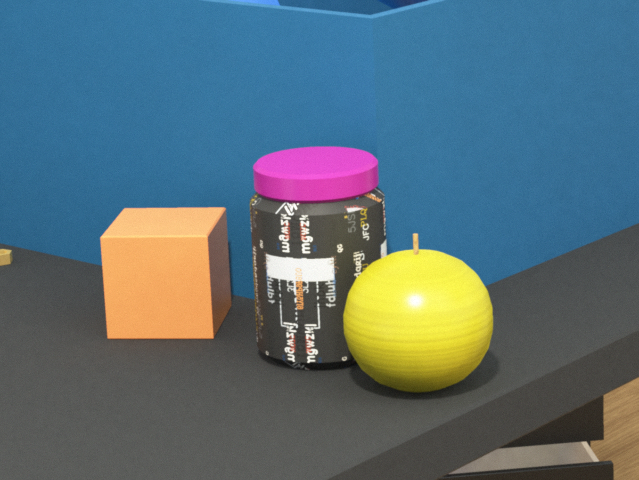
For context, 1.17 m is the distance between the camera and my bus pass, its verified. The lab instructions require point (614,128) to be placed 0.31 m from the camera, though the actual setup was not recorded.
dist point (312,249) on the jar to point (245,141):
0.14 m
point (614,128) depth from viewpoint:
1.35 m
